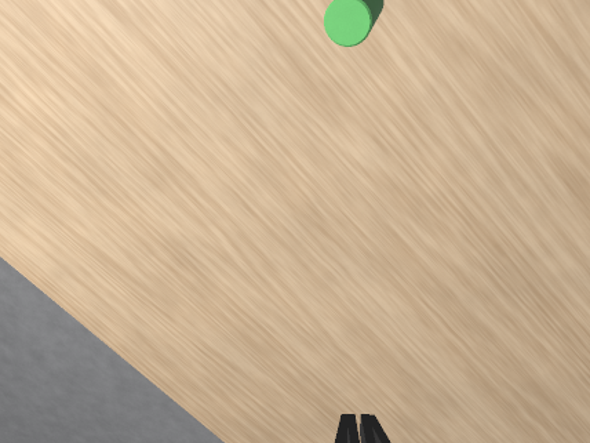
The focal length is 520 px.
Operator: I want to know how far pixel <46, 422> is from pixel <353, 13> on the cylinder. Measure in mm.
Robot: 2287 mm
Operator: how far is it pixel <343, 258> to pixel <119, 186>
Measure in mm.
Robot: 226 mm
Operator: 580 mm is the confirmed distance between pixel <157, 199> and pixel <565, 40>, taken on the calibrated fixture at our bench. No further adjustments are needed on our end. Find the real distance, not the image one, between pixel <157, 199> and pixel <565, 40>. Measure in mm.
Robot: 580 mm
